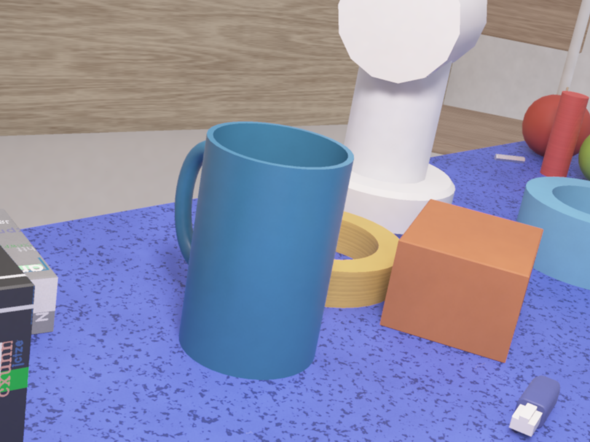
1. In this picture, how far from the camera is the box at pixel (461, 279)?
0.52 m
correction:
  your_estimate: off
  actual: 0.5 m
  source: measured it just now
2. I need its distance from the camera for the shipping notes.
0.5 m
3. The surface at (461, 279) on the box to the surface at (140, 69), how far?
2.79 m
